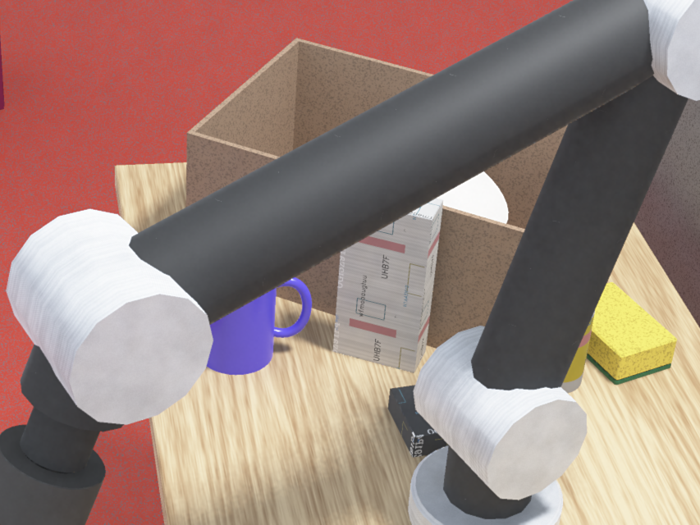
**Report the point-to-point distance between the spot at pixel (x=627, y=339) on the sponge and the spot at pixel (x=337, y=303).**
30 centimetres.

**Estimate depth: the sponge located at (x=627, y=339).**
164.1 centimetres.

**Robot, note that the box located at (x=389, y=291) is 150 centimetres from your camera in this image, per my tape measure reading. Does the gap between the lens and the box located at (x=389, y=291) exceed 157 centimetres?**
No.

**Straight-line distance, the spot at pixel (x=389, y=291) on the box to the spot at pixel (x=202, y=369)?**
47.7 centimetres.

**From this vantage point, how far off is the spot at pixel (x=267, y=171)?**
106.4 centimetres.

